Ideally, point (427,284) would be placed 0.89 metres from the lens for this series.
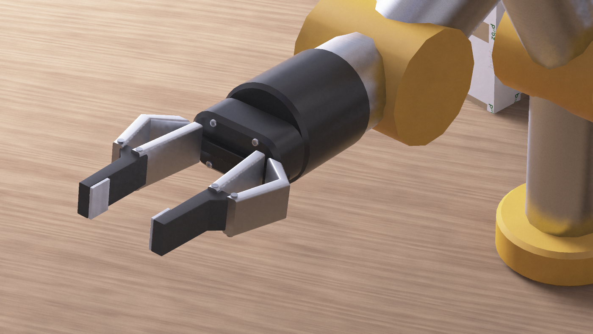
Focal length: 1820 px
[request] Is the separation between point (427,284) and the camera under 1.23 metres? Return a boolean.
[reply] false
